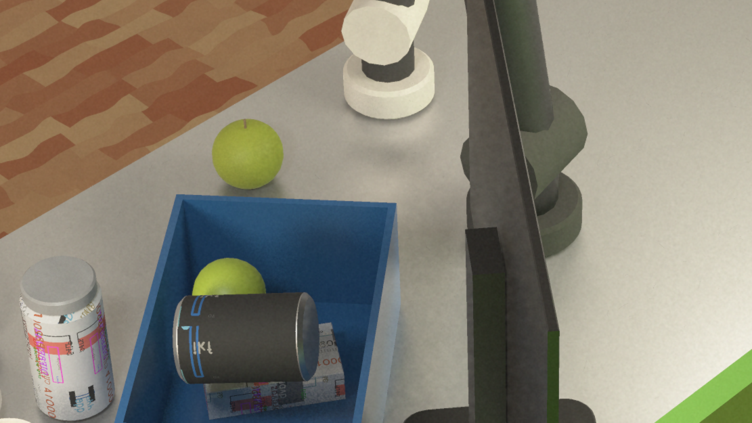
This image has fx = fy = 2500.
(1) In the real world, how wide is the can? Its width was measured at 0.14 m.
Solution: 0.14 m
